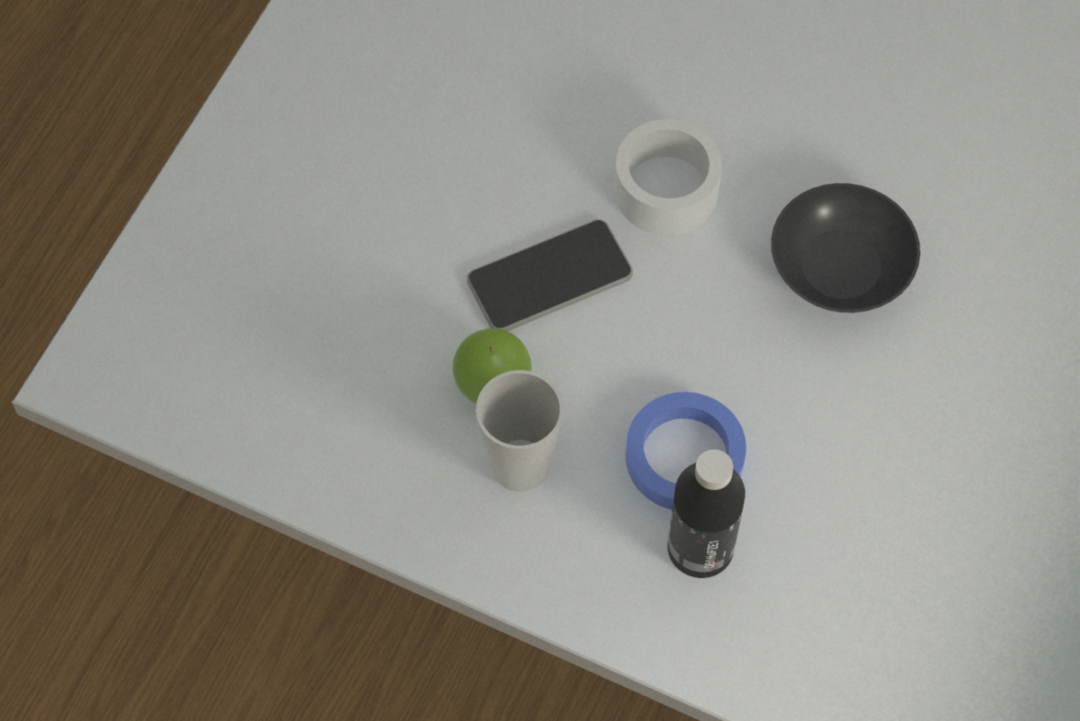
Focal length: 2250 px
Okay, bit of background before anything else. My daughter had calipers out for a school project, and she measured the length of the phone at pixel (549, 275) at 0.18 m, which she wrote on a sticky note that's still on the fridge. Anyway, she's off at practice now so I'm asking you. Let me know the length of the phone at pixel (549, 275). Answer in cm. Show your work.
True span = 18.0 cm (your figure)
No estimate is needed, so the answer is 18.0 cm.
